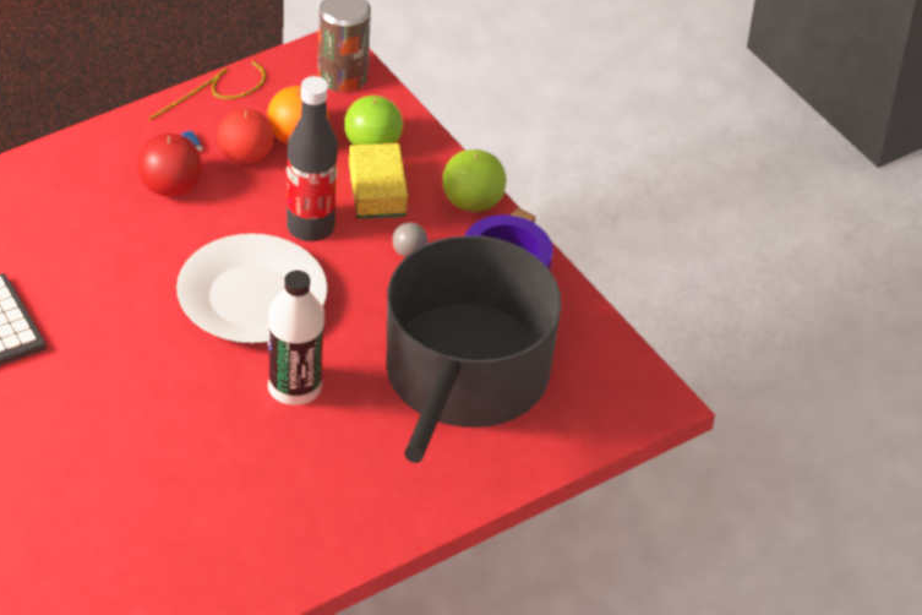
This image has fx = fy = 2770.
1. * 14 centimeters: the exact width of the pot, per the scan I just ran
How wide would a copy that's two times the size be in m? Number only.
0.28
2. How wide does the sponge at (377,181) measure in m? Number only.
0.05
